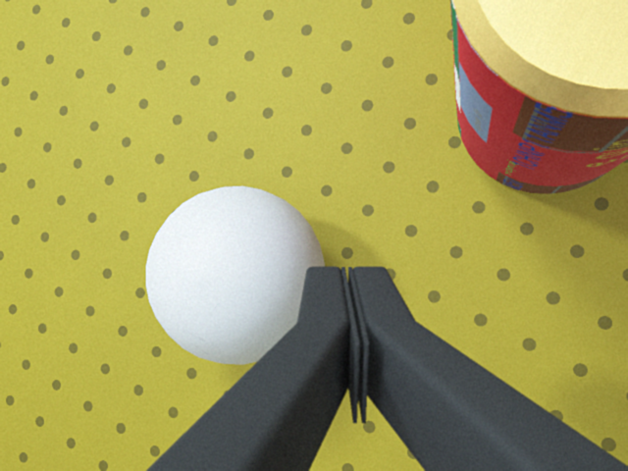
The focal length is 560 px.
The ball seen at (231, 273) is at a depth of 0.181 m.
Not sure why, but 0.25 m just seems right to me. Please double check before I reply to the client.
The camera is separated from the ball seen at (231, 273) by 0.181 m.
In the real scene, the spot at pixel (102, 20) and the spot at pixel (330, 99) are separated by 0.124 m, point to point.
